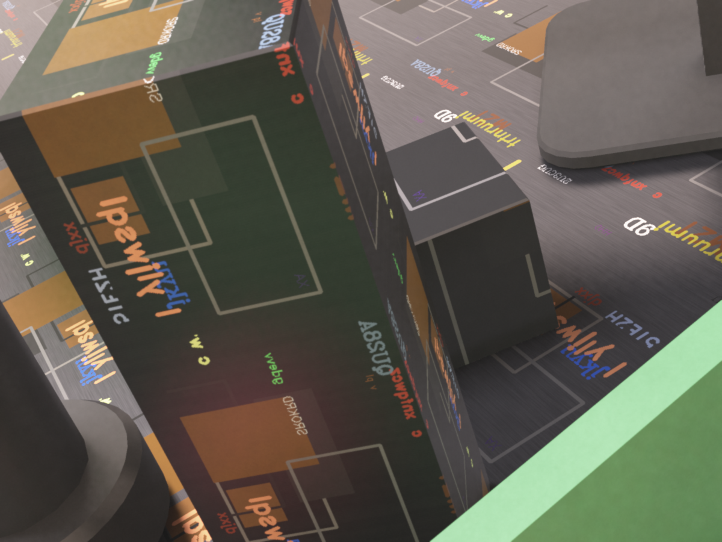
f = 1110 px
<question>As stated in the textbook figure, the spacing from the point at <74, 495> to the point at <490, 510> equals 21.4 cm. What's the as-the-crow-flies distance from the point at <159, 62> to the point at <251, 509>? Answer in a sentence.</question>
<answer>It comes to 12.8 cm.</answer>
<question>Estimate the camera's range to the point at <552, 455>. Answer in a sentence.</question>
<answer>The depth is 22.6 cm.</answer>
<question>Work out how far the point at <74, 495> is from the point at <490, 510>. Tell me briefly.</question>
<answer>Straight line: 21.4 cm.</answer>
